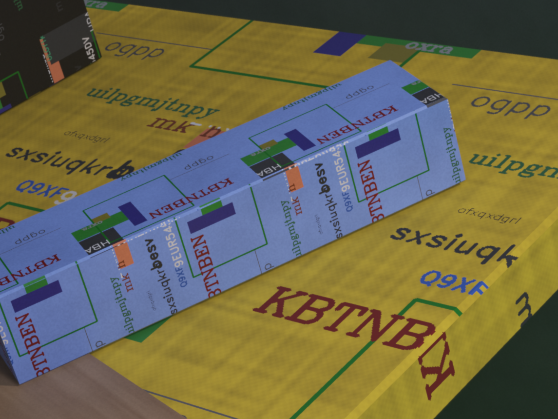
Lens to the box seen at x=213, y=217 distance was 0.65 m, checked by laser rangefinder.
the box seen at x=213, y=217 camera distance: 0.65 m.
